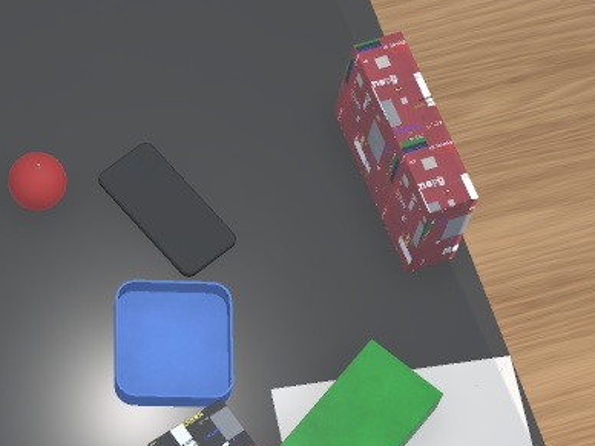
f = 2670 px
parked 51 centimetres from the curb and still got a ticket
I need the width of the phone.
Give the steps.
Distance from the camera ≈ 294.7 cm
Opposite edges: (143, 230), (191, 187)
Apparent size = √((191 - 143)² + (230 - 187)²) = 64 px
True size = distance from the camera × apparent size / focal length = 294.7 × 64 / 2670 = 7.1 cm
